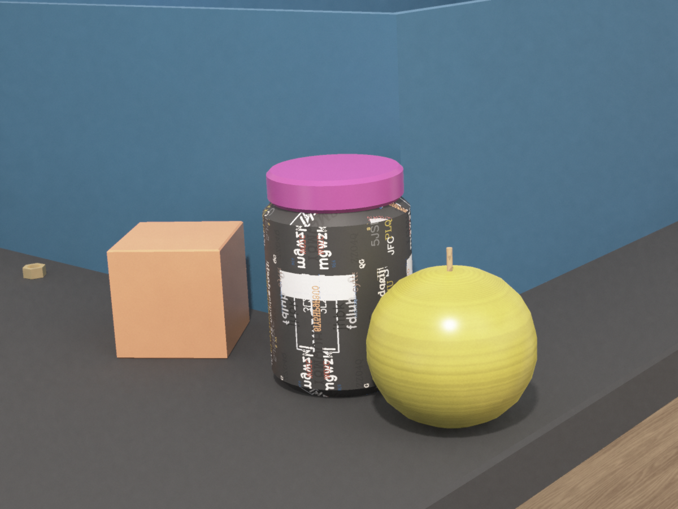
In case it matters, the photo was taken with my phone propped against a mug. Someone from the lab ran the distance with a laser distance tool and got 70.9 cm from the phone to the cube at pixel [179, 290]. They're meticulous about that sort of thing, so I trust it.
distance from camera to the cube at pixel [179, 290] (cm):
70.9
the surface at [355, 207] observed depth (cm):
62.5
